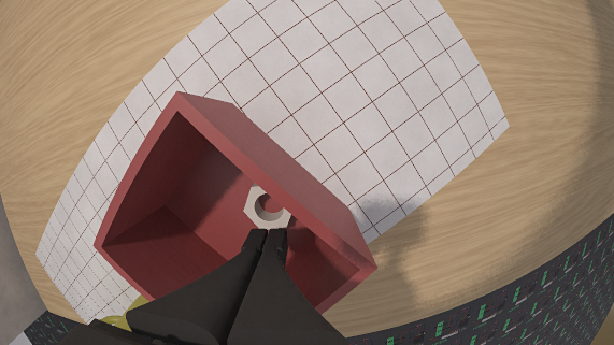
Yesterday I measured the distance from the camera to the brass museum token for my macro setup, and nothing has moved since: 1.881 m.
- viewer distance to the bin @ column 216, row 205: 0.188 m
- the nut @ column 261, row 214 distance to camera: 0.179 m
